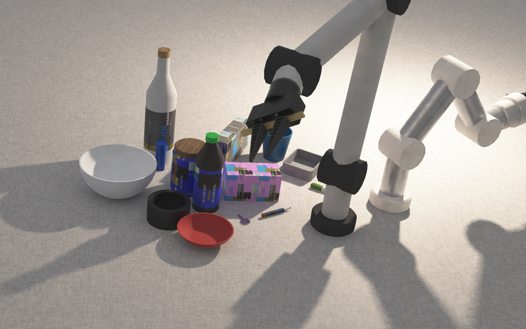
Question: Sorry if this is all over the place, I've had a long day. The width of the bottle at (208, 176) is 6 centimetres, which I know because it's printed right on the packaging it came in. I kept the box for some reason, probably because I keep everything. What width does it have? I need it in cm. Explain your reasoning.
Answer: Real span ≈ 6.0 cm (from the question)
No estimate is needed, so the answer is 6.0 cm.
